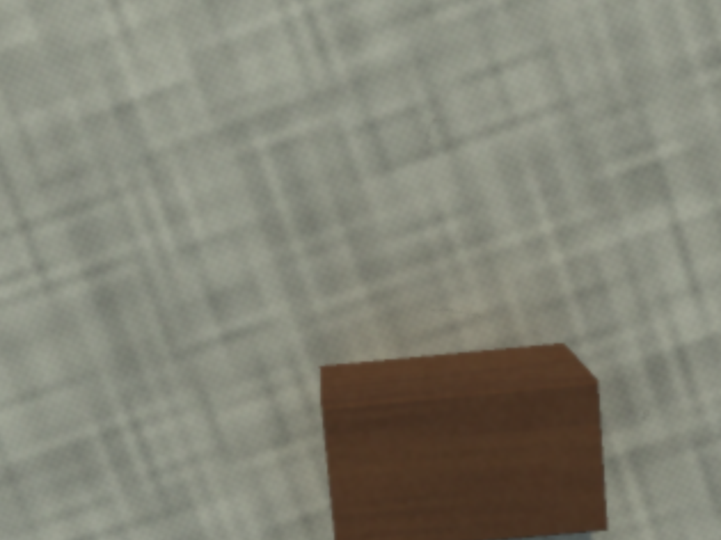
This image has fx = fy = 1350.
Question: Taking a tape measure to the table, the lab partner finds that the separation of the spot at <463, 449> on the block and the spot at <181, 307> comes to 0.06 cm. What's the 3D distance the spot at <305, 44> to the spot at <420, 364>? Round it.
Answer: 0.07 m

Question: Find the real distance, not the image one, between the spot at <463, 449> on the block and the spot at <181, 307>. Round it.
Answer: I think there's been a mix-up: it looks like 0.06 m, not 0.06 cm.

